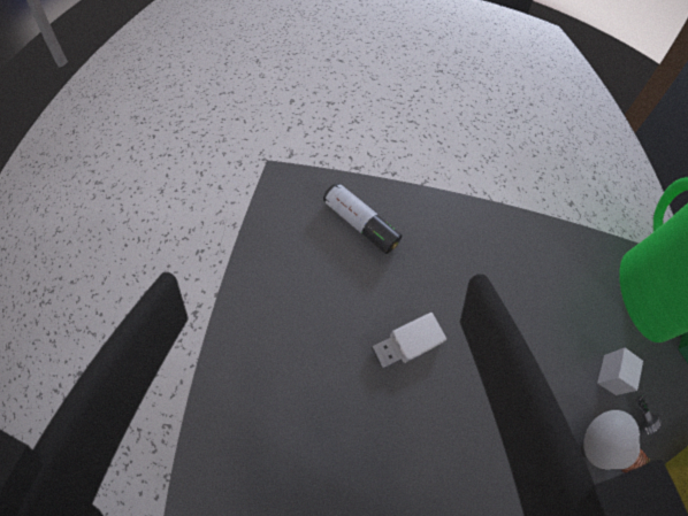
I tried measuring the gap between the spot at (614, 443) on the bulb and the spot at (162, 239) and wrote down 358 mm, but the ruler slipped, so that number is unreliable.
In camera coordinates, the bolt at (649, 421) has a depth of 138 mm.
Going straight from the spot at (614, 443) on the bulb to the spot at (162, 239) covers 283 mm.
